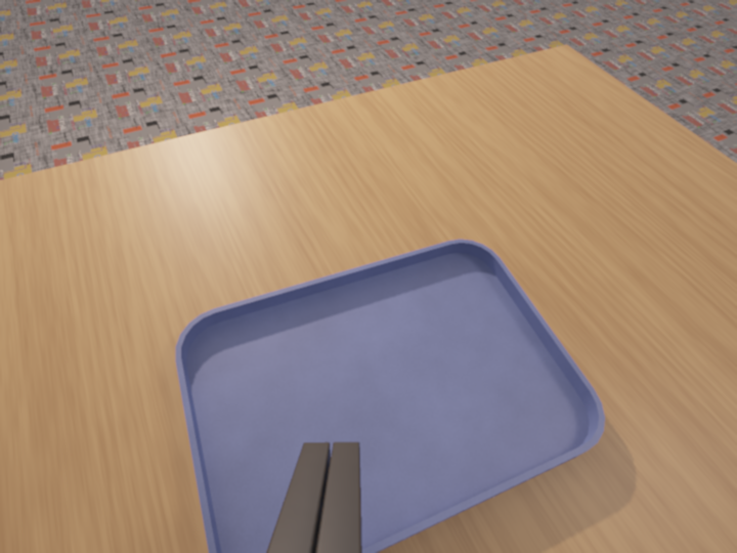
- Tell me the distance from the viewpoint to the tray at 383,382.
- 9.8 inches
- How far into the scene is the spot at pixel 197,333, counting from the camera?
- 10.1 inches
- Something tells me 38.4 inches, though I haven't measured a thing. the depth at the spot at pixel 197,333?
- 10.1 inches
